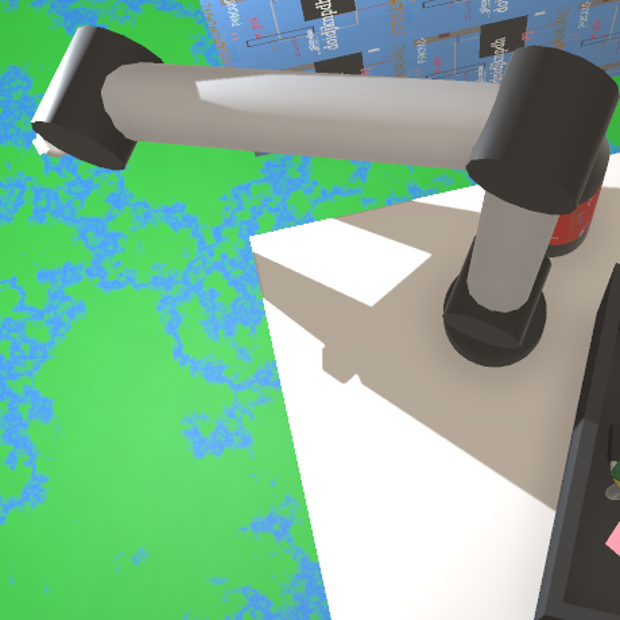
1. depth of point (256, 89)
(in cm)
Around 100.7 centimetres.
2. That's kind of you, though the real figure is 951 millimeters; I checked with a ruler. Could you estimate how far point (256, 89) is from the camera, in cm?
95.1 centimetres.
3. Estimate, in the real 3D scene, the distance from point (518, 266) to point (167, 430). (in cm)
Around 99.4 centimetres.
